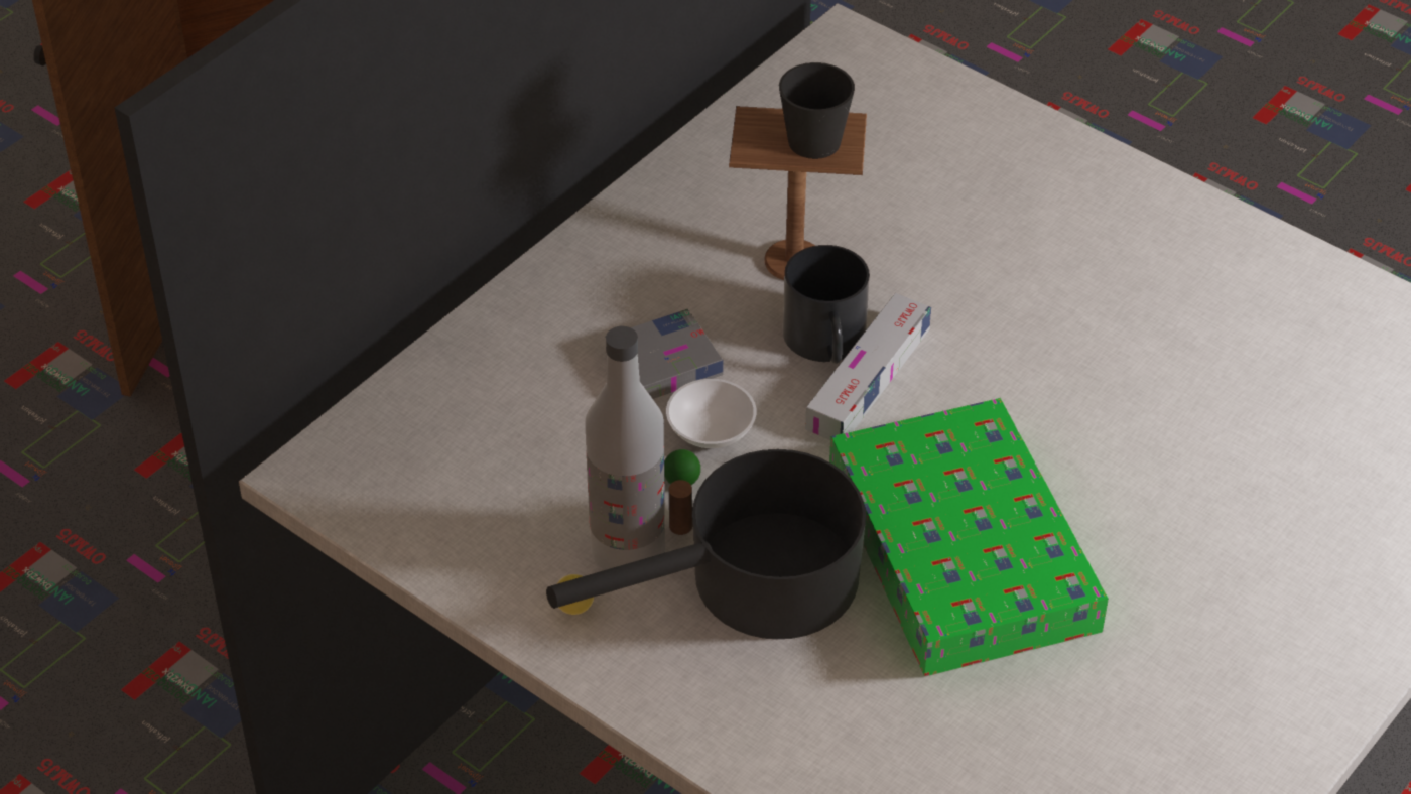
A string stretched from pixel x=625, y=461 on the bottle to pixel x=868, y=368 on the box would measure 1.3 feet.
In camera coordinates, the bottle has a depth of 8.3 feet.
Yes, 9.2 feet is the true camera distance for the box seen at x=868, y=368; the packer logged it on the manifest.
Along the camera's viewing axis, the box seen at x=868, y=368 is 9.2 feet out.
